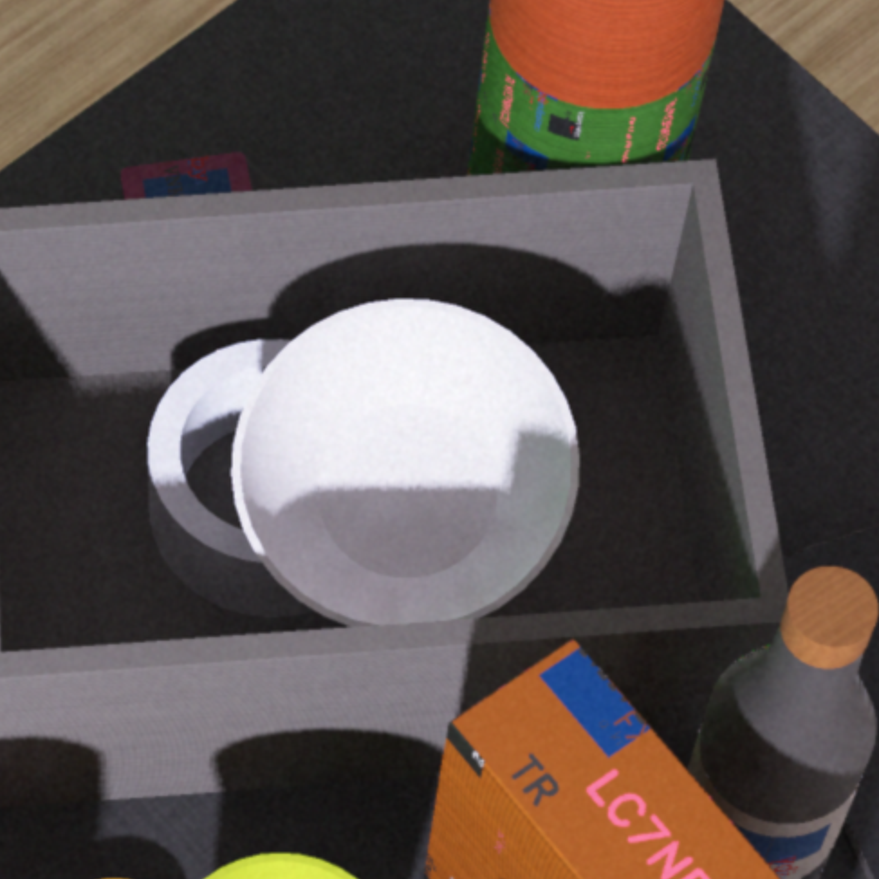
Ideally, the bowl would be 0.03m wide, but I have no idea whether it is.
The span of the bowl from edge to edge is 0.13m.
